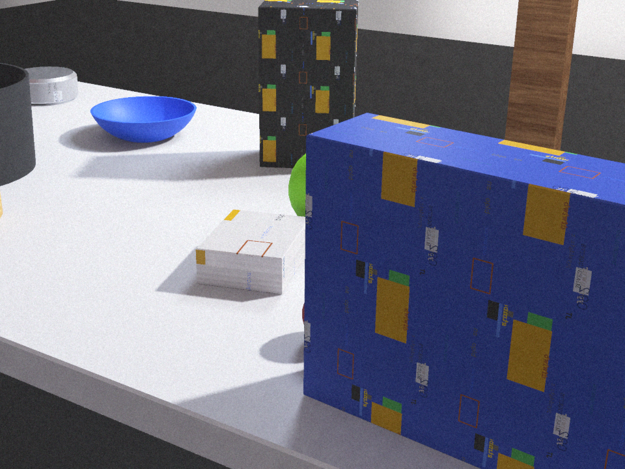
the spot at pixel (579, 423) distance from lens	44 centimeters
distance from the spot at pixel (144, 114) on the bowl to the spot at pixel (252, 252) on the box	47 centimeters
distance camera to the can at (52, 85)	117 centimeters
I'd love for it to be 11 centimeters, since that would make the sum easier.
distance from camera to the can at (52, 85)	117 centimeters
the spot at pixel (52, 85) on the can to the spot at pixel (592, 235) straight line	91 centimeters
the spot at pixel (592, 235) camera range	41 centimeters
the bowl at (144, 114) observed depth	109 centimeters
